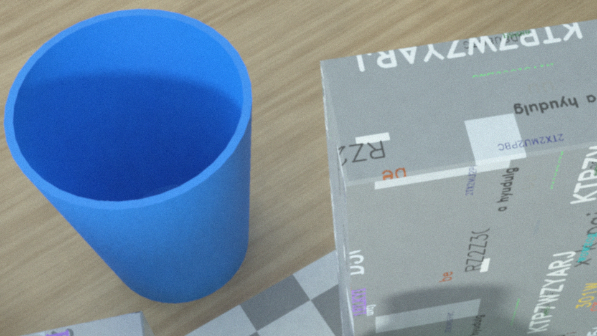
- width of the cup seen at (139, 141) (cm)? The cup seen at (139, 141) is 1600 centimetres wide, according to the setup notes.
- I think there's been a mix-up: it looks like 10.8 centimetres, not 1600 centimetres.
